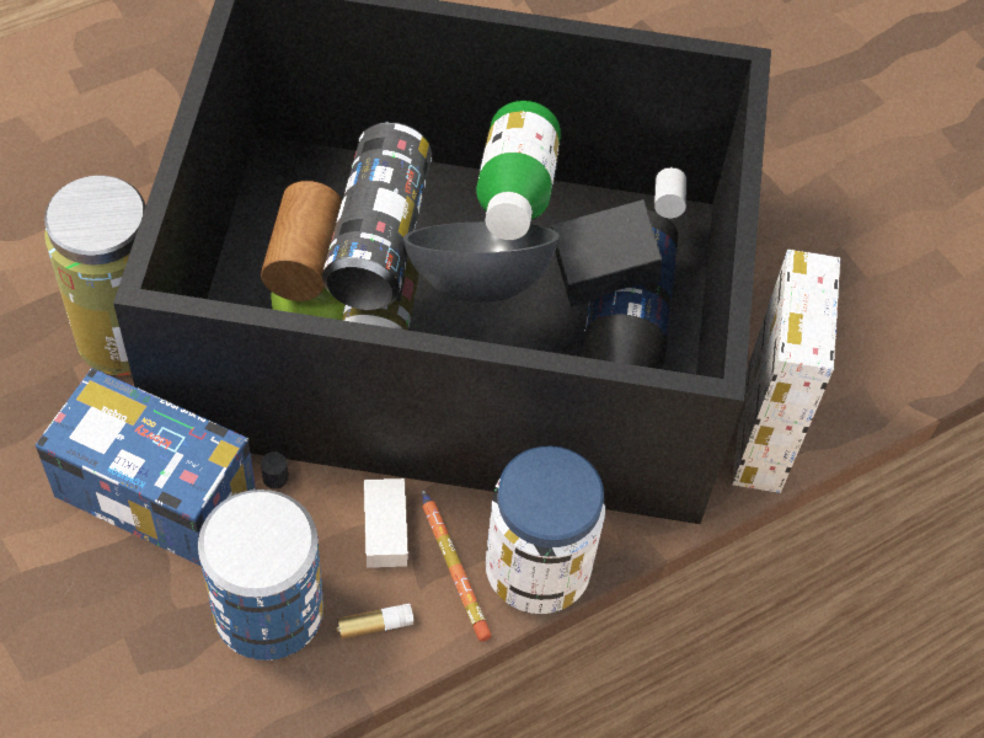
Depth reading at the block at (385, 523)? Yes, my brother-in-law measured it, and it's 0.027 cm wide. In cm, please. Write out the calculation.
0.027 cm can't be right, so I'll go by the picture.
True span ≈ 2.7 cm
Opposite edges: (366, 523), (405, 522)
Span in the image = √((405 − 366)² + (523 − 522)²) = 39 px
Focal length ≈ 1630 px
Distance from the camera = focal length × true span / span in the image = 1630 × 2.7 / 39 = 112.8 cm
